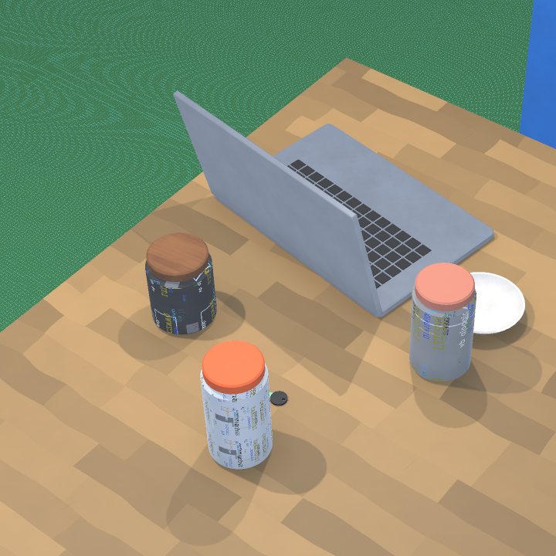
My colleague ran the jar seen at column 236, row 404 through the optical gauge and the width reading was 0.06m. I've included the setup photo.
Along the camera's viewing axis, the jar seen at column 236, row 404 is 1.25m out.
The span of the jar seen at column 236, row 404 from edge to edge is 0.06m.
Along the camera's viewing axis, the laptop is 1.39m out.
